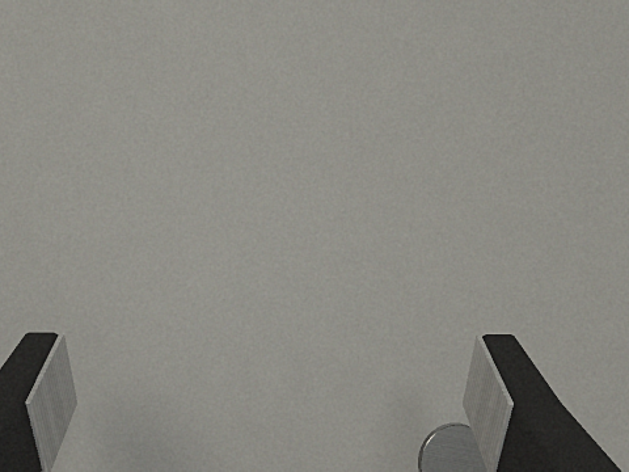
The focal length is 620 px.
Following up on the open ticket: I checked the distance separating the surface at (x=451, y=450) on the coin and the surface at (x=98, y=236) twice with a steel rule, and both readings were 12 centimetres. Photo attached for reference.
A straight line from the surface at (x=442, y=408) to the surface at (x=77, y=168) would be 12.6 centimetres long.
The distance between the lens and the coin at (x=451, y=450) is 18.7 centimetres.
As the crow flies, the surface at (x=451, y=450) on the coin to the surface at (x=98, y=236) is 12 centimetres.
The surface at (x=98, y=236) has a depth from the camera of 16.2 centimetres.
